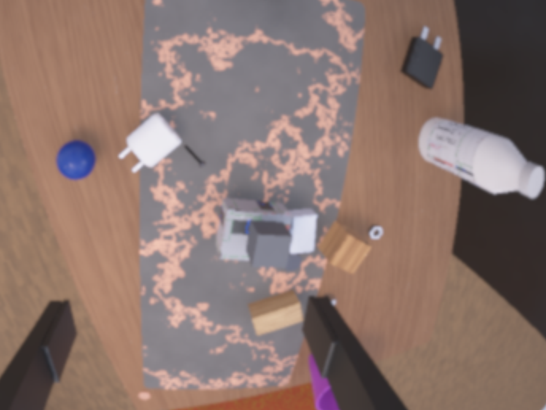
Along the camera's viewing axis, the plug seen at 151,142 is 302 mm out.
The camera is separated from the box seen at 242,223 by 342 mm.
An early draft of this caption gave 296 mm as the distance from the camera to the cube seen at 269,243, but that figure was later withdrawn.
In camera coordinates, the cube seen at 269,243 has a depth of 319 mm.
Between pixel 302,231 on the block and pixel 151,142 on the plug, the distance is 187 mm.
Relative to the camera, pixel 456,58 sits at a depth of 385 mm.
